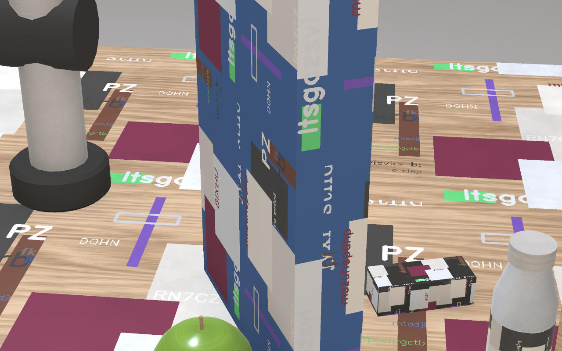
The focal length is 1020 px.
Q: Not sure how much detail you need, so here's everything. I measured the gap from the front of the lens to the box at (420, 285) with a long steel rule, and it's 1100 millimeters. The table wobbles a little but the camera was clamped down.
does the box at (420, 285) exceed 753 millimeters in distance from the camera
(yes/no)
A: Yes
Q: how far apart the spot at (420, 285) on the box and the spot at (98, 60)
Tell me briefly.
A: I get 880 millimeters.
